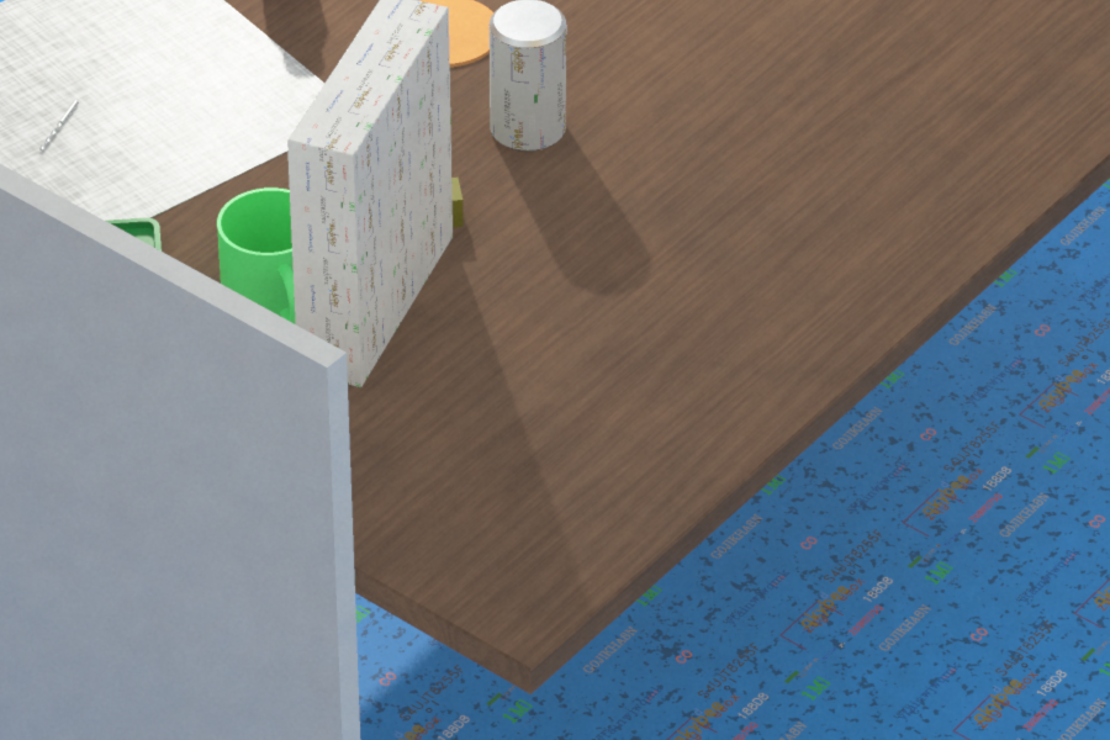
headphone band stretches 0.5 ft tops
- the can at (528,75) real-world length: 0.4 ft
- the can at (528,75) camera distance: 13.7 ft
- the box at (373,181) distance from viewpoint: 12.9 ft
